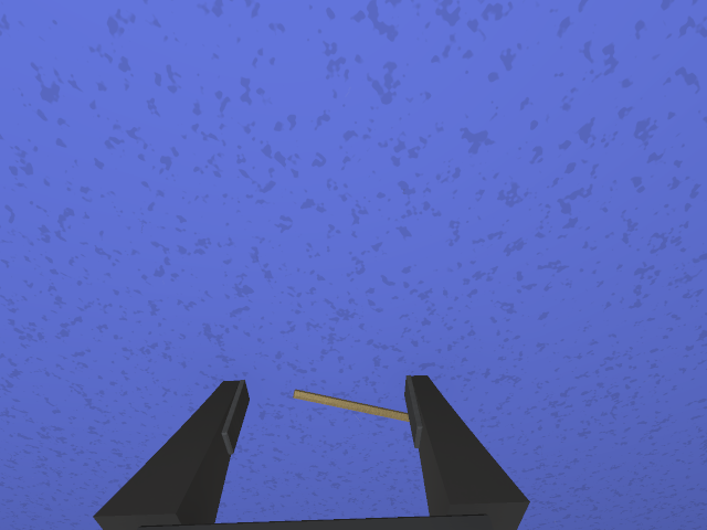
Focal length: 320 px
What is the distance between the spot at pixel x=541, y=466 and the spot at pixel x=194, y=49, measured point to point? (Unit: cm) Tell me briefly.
About 22.5 cm.

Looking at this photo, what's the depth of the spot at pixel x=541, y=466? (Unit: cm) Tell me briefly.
Roughly 16.9 cm from the viewpoint.

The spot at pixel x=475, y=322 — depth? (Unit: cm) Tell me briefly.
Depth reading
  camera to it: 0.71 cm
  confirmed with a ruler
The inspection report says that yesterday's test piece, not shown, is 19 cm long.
About 11.8 cm, going by the photo. Is 0.71 cm a typo?

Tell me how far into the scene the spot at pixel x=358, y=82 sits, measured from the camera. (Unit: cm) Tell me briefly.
The camera is 7.9 cm from the spot at pixel x=358, y=82.

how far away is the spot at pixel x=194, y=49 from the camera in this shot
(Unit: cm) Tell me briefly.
Depth: 7.5 cm.

